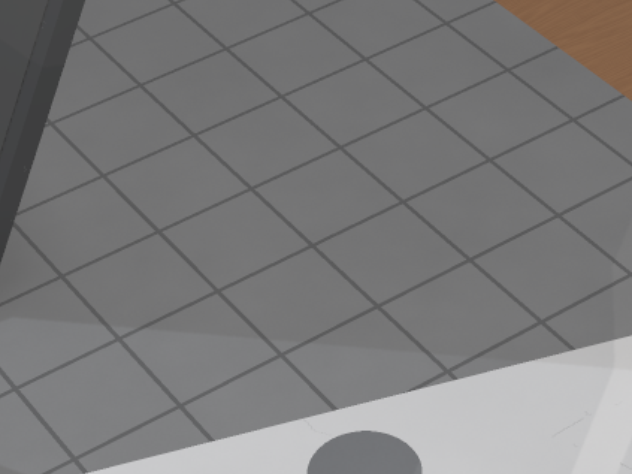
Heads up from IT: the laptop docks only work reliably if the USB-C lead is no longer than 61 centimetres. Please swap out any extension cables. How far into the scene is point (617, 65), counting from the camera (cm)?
About 199.8 centimetres.
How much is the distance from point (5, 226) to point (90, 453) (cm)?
About 9.4 centimetres.
